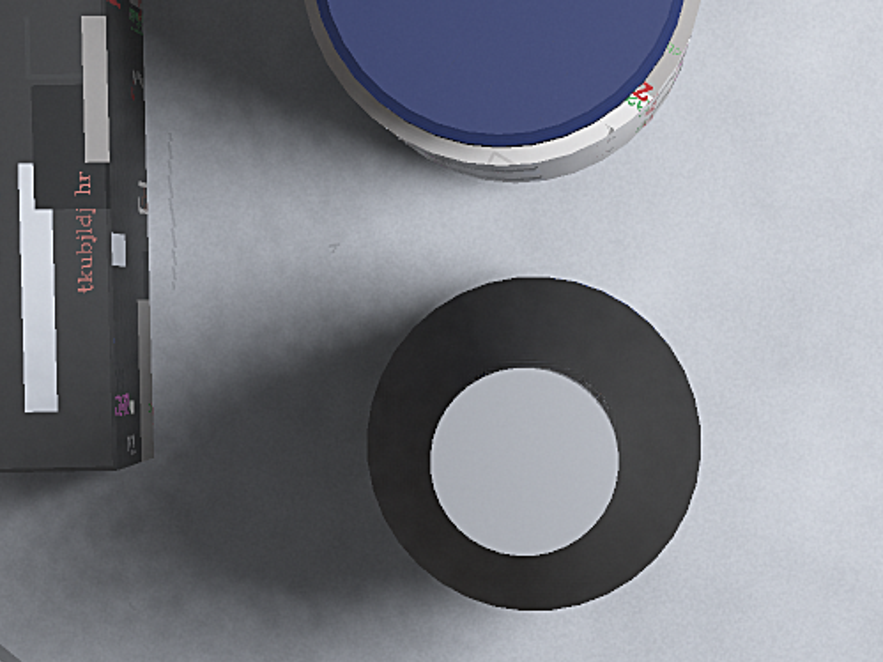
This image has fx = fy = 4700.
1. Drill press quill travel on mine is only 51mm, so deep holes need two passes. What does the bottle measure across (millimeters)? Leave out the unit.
59
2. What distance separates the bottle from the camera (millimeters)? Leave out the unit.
748
